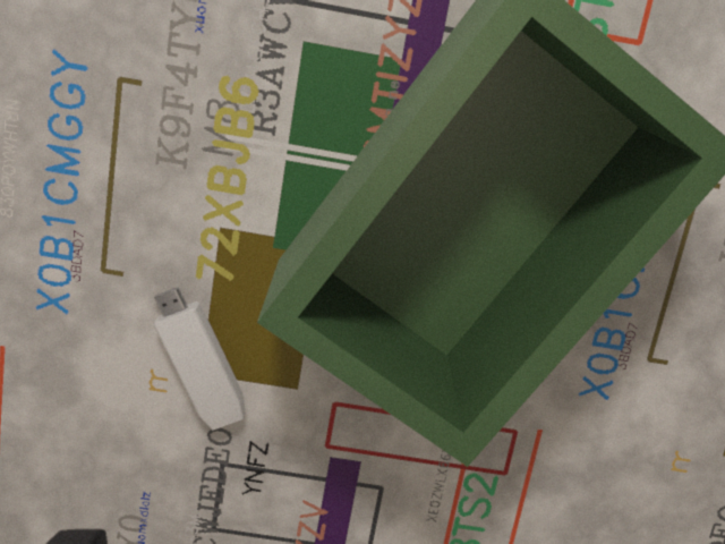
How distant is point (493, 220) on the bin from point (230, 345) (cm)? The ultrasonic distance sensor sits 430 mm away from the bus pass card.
9.1 centimetres

